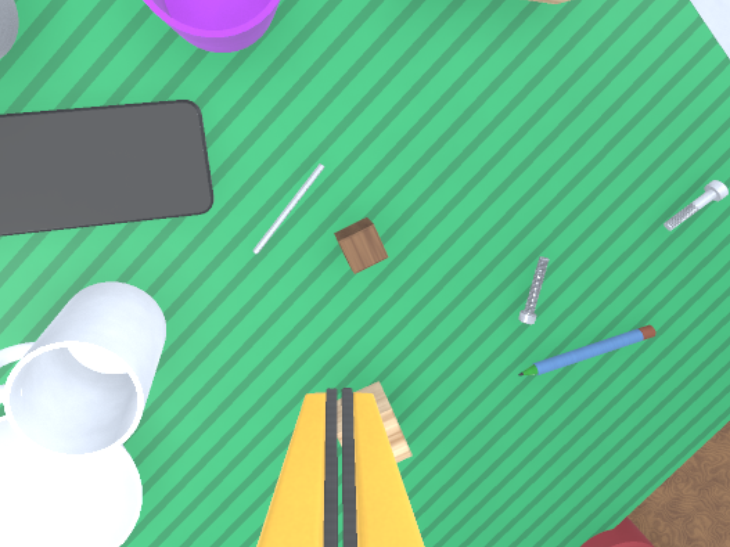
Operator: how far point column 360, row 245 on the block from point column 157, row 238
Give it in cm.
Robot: Roughly 13.8 centimeters in a straight line.
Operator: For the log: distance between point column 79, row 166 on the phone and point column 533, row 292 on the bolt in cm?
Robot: My estimate is 33.3 centimeters.
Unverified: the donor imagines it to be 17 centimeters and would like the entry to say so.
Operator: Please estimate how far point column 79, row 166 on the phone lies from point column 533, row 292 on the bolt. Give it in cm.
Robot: Estimated: 33.3 centimeters.
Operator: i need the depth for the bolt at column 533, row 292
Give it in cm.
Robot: 45 centimeters or so.
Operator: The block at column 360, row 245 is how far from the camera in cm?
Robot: Around 39.2 centimeters.
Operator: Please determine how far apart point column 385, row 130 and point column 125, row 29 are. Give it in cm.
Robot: They're about 17.7 centimeters apart.
